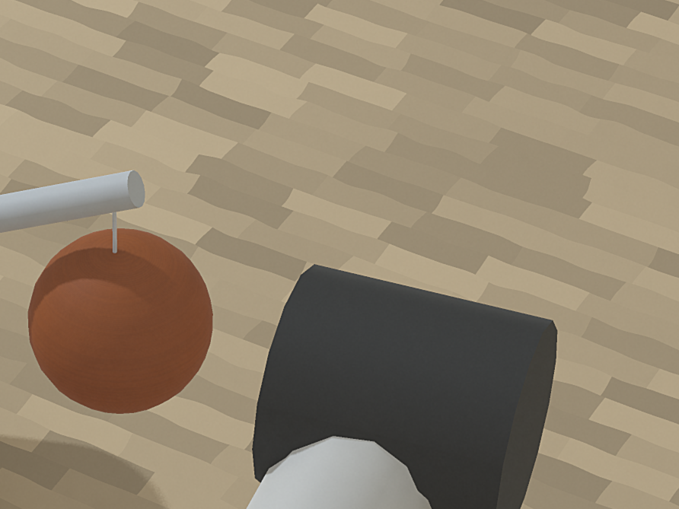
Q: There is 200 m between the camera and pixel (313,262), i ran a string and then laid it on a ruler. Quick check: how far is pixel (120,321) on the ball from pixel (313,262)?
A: about 0.417 m
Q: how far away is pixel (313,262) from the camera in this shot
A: About 1.459 m, going by the photo. Is 200 m a typo?
